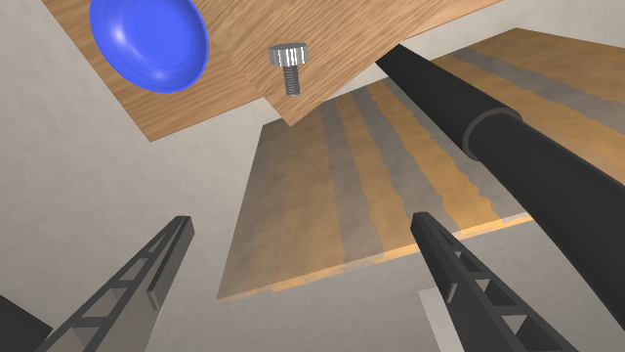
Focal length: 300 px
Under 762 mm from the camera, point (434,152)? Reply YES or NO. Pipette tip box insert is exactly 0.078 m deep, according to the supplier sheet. YES
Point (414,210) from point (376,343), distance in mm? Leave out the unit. 1884
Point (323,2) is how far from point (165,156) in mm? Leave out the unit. 1034
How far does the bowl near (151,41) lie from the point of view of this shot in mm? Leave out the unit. 373
